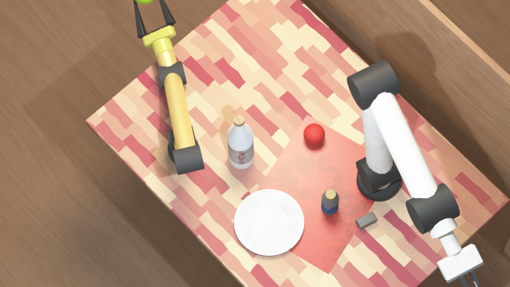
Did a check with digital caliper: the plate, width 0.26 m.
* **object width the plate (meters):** 0.26
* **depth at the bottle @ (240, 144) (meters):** 6.1
